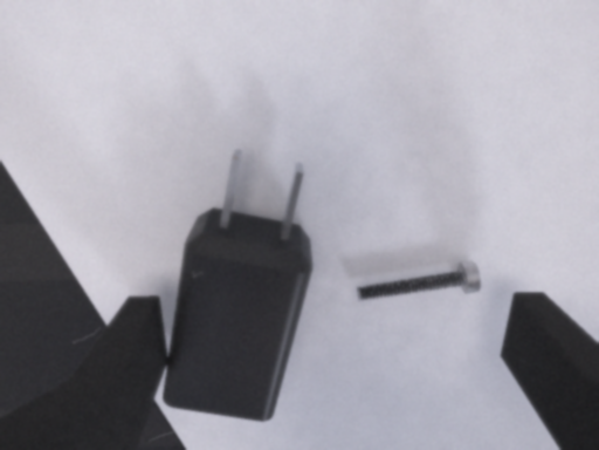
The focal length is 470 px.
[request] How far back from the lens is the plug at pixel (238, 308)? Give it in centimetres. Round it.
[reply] 9 cm.
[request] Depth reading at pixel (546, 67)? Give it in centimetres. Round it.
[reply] 10 cm.
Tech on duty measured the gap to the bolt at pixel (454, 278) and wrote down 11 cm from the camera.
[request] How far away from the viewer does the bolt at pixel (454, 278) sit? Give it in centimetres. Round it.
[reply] 11 cm.
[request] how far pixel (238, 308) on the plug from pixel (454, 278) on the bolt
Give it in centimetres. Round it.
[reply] 5 cm.
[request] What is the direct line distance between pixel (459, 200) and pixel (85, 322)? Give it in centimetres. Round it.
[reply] 10 cm.
